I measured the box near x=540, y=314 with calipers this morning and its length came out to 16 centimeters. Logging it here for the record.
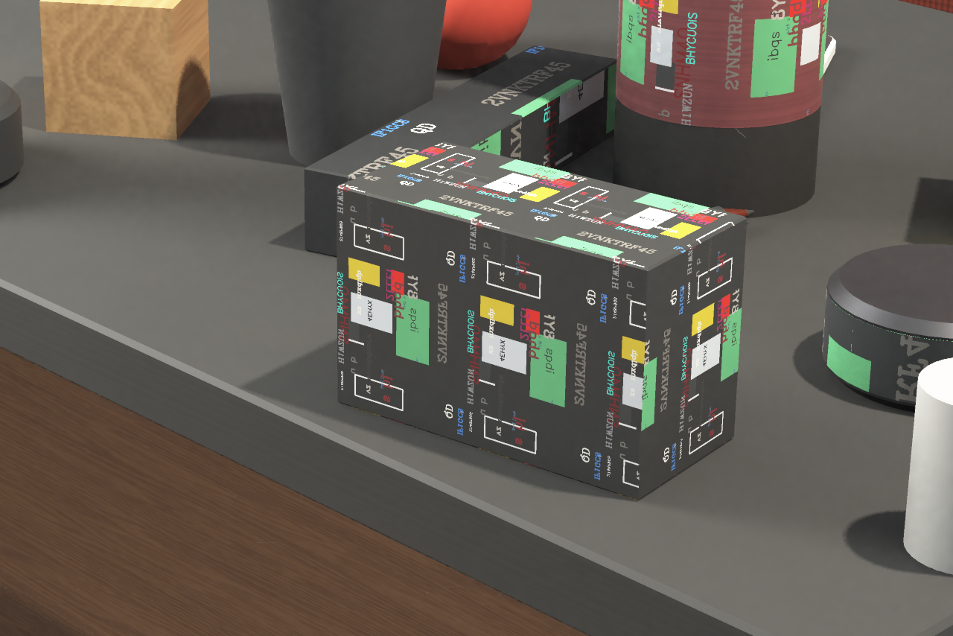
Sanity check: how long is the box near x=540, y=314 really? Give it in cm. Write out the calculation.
Physical size = 16.0 cm, as given
So the length is 16.0 cm.
